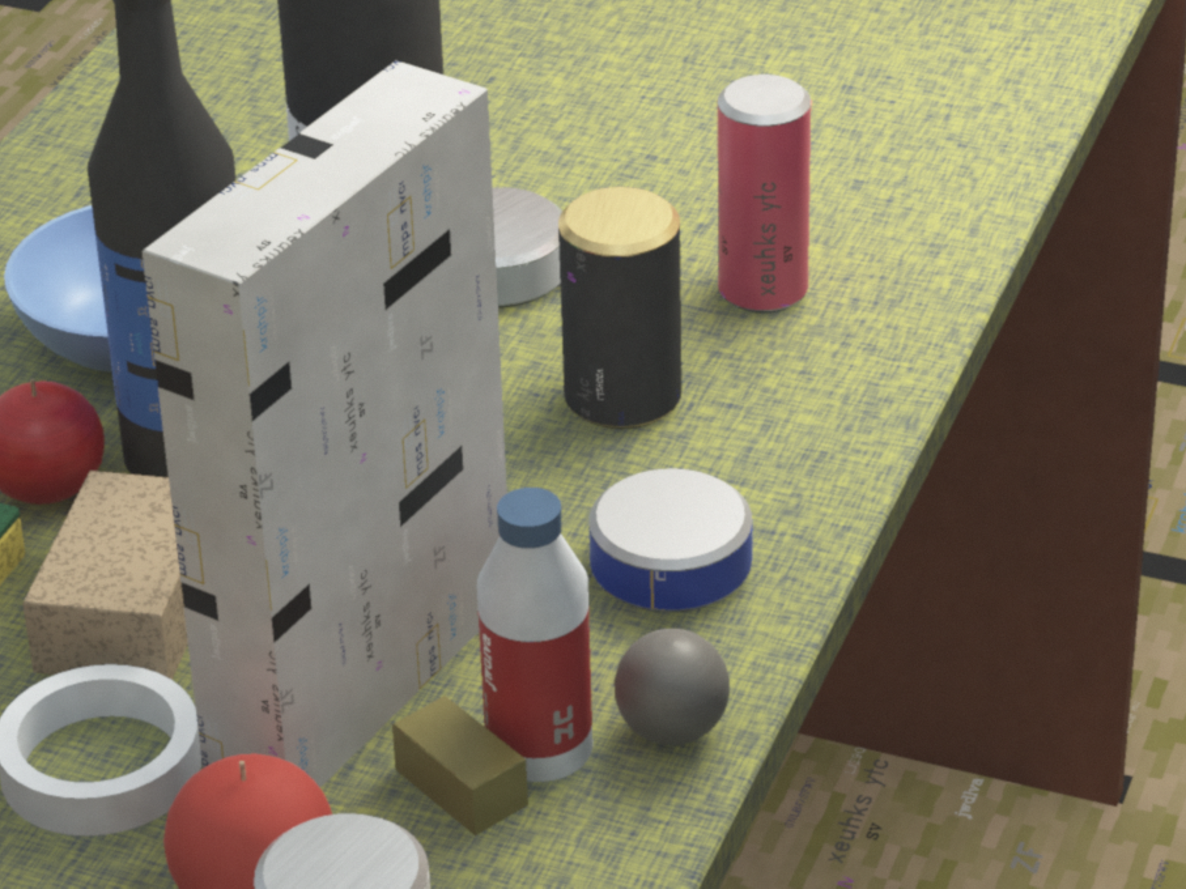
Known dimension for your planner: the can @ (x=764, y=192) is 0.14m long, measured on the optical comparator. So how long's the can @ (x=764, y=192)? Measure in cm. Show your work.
Real span = 14.0 cm (as stated)
So the length is 14.0 cm.
